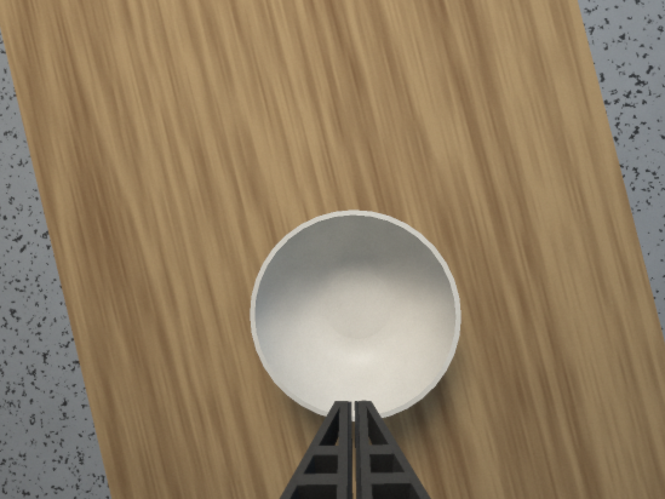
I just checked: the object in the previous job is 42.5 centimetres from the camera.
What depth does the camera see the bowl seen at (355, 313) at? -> 24.8 centimetres.
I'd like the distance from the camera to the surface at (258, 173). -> 26.2 centimetres.
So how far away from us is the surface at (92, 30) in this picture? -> 27.9 centimetres.
